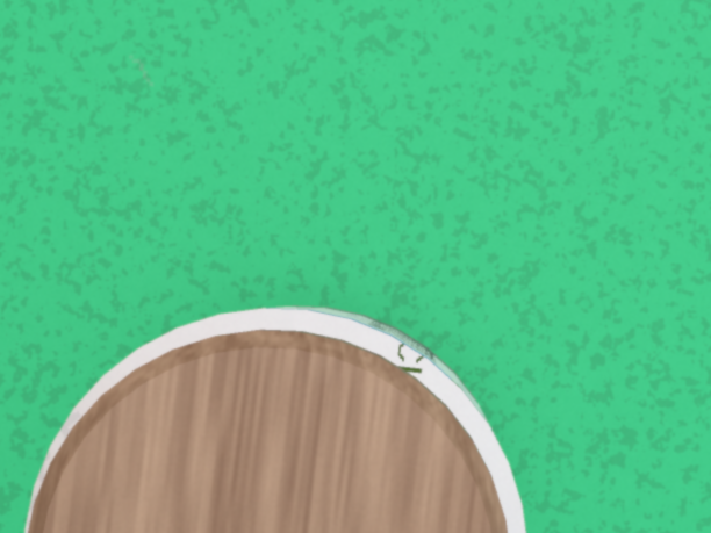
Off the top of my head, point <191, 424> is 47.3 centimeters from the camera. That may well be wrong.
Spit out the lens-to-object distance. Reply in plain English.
The distance from the camera to point <191, 424> is 34.3 centimeters.
